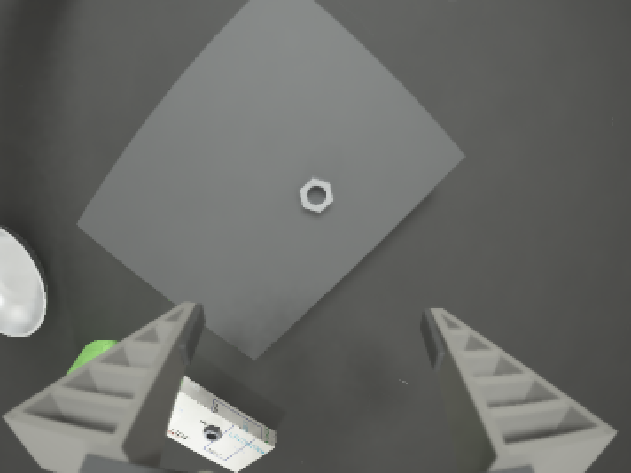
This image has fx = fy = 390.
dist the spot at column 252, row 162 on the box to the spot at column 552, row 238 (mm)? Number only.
281
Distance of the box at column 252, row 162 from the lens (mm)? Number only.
201
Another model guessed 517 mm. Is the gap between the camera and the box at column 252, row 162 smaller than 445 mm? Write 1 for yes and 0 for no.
1
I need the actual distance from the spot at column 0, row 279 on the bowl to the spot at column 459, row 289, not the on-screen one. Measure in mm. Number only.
430
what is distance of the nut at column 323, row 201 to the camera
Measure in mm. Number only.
204
